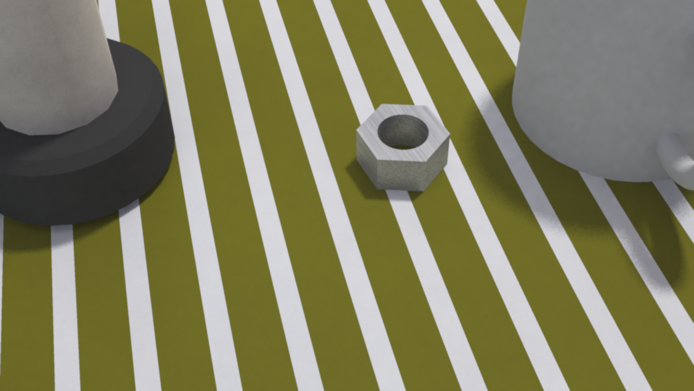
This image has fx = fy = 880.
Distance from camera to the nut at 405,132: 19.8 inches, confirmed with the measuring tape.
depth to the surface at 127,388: 15.9 inches.
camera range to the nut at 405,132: 19.8 inches.
